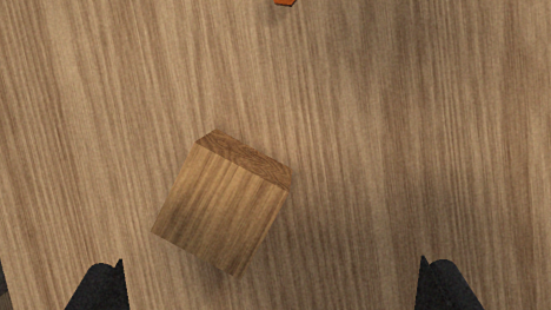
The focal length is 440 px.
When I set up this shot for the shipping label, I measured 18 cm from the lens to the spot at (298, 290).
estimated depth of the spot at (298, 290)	18 cm.
